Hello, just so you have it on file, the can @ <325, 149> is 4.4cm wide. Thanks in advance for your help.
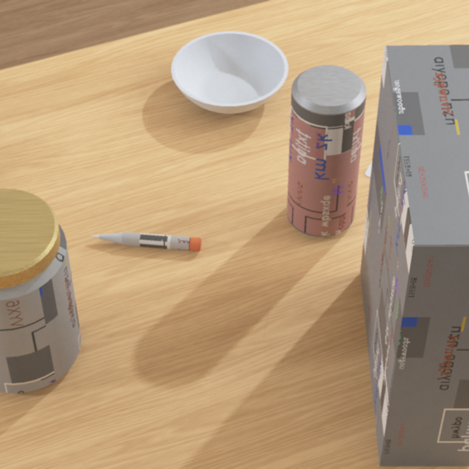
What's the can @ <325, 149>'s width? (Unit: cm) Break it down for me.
Physical size = 4.4 cm (as stated)
Answer: 4.4 cm
